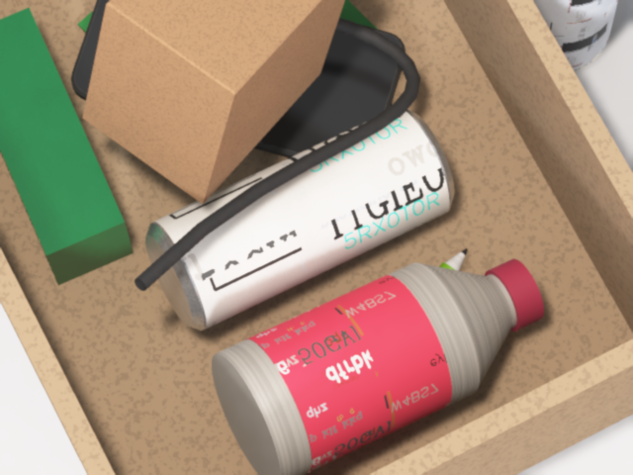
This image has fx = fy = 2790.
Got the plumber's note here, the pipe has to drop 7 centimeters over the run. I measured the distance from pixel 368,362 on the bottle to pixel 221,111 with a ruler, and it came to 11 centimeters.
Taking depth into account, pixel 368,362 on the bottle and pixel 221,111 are 11 centimeters apart.
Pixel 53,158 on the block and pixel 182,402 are 10 centimeters apart.
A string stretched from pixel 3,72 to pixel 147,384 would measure 13 centimeters.
